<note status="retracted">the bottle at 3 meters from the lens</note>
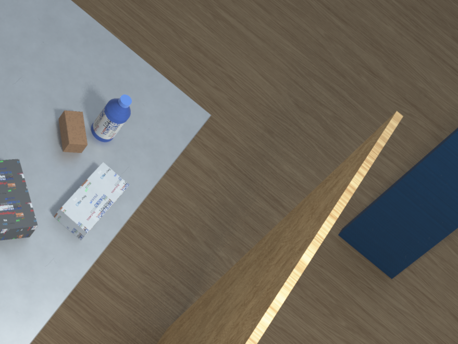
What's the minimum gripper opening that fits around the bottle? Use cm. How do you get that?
Depth: about 340.1 cm
Endpoints: (102, 110), (122, 125)
Span in the image = sqrt((122 - 102)^2 + (125 - 110)^2) = 25 px
Focal length: about 1400 px
True span = depth * span in the image / focal length = 340.1 * 25 / 1400 = 6.1 cm
